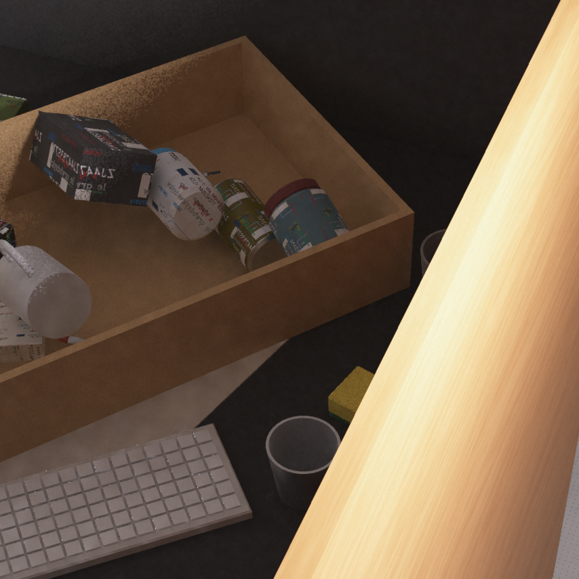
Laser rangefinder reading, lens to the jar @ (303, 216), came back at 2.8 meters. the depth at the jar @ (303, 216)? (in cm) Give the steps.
Depth ~ 280.0 cm (from the question)
Answer: 280.0 cm
